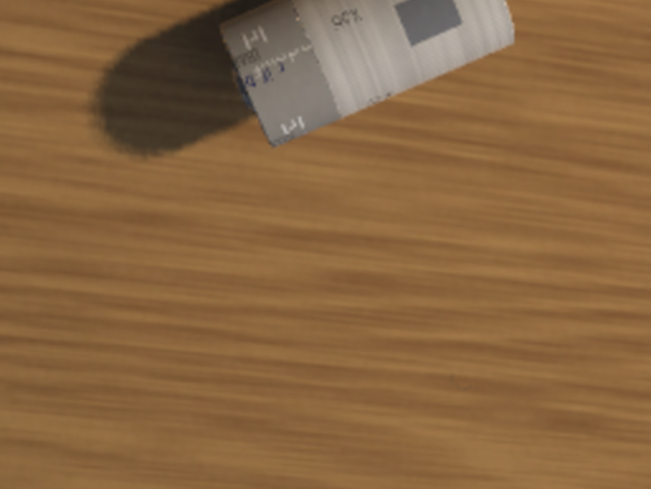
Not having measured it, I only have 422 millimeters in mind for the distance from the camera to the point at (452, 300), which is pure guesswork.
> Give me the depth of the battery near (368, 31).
288 millimeters.
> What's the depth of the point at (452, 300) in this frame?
357 millimeters.
